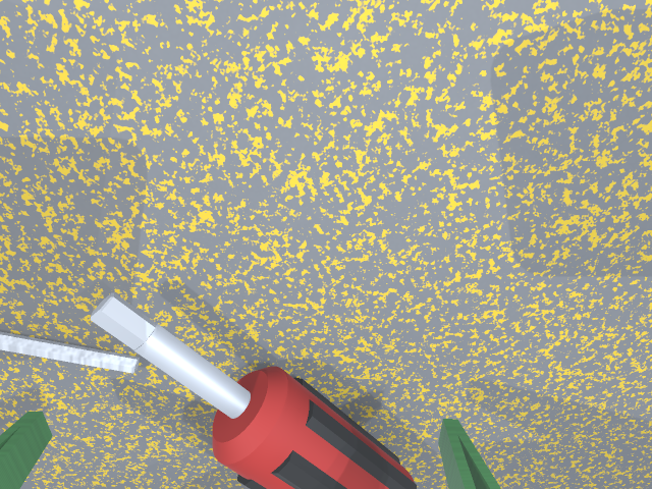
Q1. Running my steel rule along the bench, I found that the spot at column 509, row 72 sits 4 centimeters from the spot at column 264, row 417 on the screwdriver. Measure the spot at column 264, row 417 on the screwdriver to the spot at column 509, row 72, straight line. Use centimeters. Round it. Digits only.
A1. 4

